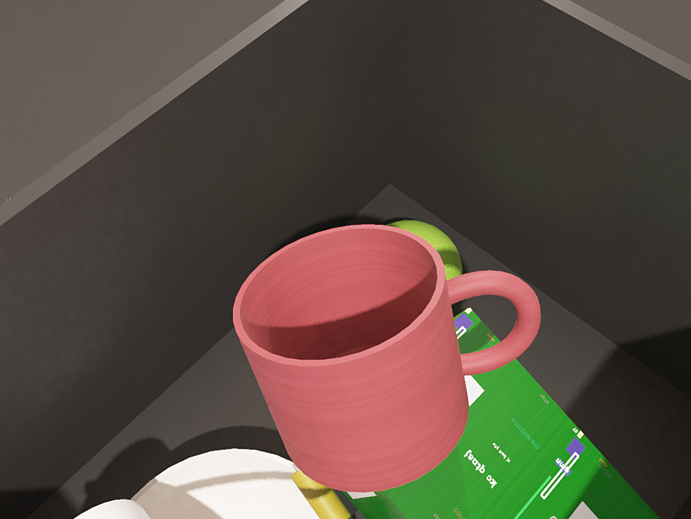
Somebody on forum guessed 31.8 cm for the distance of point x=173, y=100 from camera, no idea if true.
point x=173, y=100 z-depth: 30.8 cm.
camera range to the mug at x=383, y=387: 27 cm.
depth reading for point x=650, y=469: 44.1 cm.
